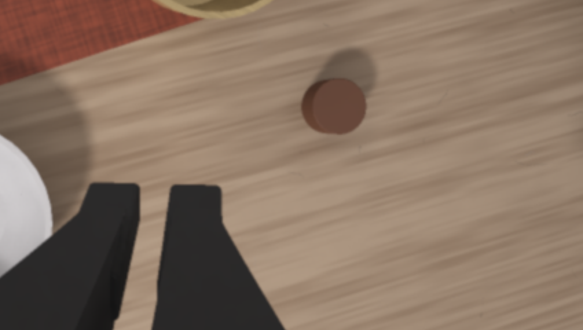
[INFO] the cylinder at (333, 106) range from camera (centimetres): 42.3
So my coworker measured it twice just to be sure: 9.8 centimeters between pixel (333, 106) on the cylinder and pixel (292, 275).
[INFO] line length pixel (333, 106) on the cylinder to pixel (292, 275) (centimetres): 9.8
